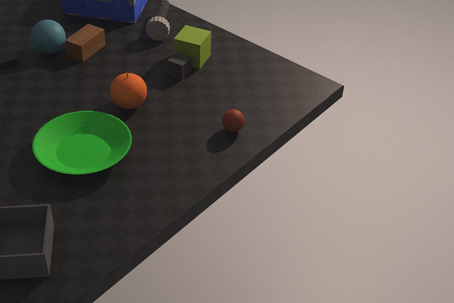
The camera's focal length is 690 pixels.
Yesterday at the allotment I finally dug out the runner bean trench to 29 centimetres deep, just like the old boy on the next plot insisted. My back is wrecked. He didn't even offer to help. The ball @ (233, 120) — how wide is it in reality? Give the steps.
Depth ≈ 119.7 cm
Opposite edges: (222, 120), (244, 120)
Size in pixels = 244 − 222 = 22 px
True size = depth × size in pixels ÷ focal length = 119.7 × 22 ÷ 690 = 3.8 cm
